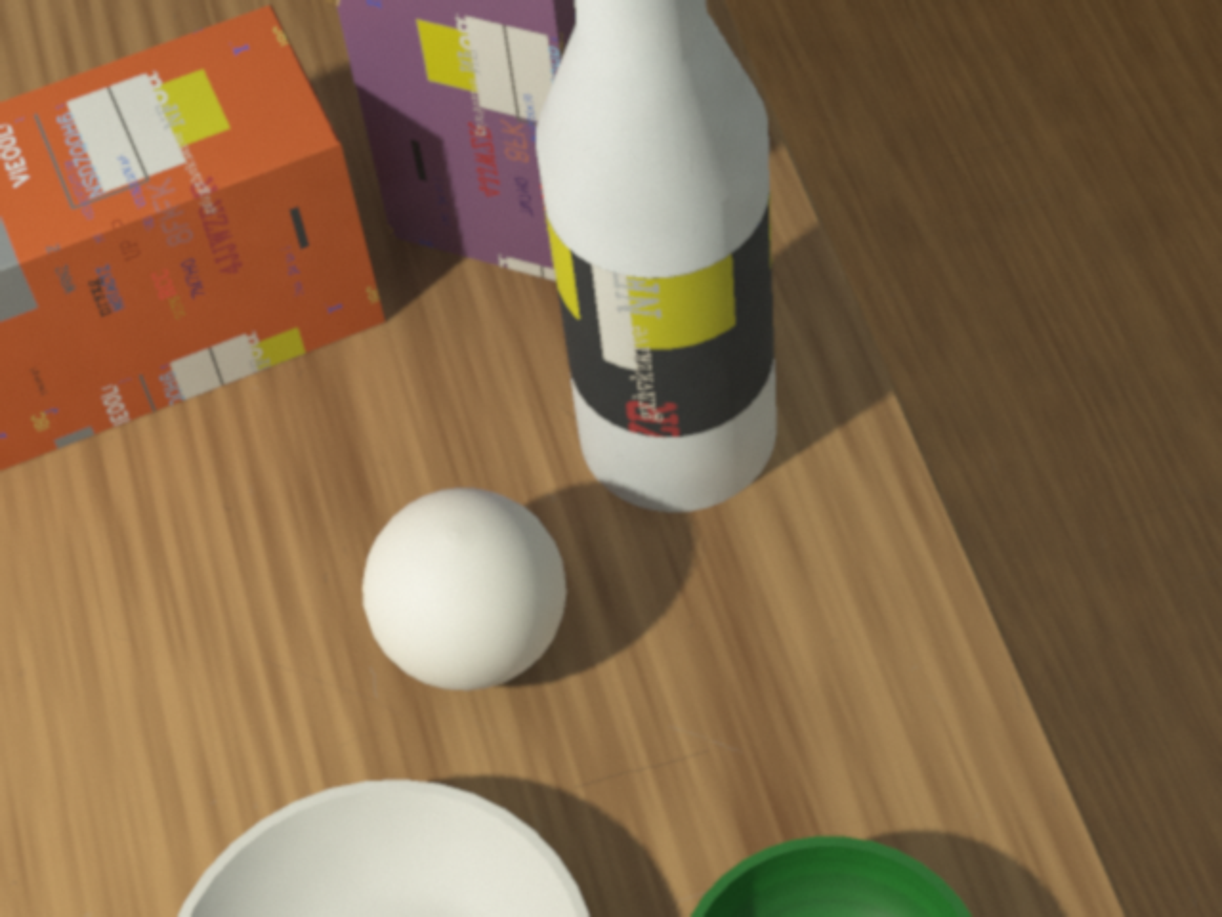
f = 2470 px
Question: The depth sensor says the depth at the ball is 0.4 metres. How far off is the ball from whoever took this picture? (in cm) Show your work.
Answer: Depth ≈ 40.0 cm (as stated)
Answer: 40.0 cm
